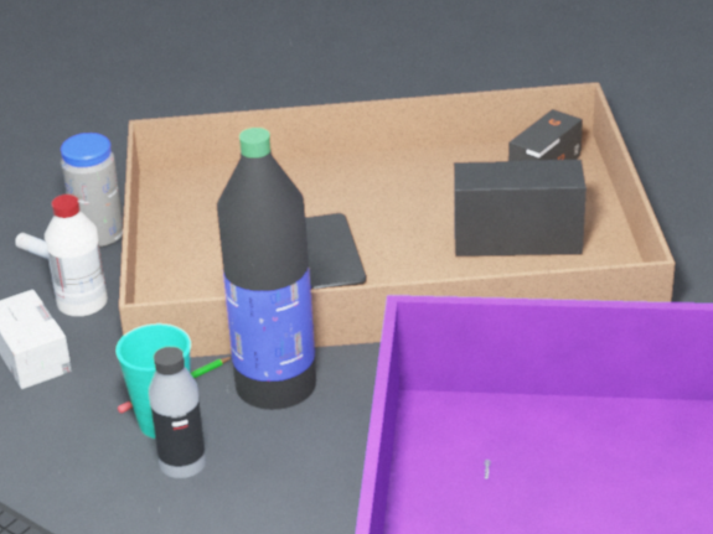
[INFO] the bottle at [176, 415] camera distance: 1.6 metres.
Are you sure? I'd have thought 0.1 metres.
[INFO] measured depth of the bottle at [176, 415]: 1.6 metres.
